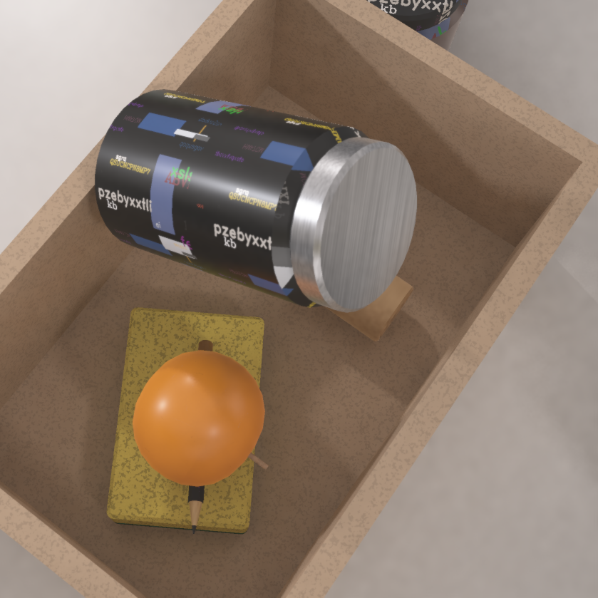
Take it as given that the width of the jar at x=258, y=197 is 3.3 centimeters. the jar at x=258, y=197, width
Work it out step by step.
Real span = 3.3 cm (from the question)
No estimate is needed, so the answer is 3.3 cm.
